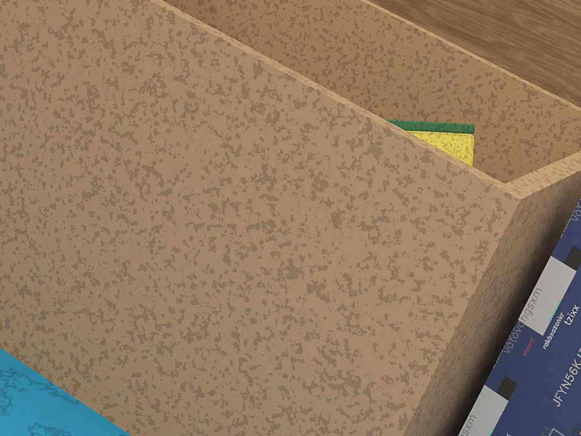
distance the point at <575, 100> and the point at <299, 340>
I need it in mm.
3612 mm.

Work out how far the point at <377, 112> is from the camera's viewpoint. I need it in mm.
975 mm.

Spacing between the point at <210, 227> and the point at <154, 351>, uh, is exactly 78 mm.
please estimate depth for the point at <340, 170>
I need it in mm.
681 mm.

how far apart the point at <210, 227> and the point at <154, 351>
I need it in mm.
78 mm.

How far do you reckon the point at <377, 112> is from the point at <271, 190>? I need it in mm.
294 mm.

